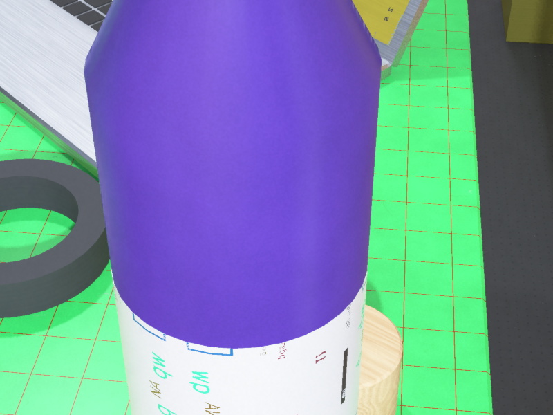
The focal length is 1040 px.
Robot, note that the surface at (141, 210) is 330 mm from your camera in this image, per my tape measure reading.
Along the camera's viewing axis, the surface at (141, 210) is 330 mm out.
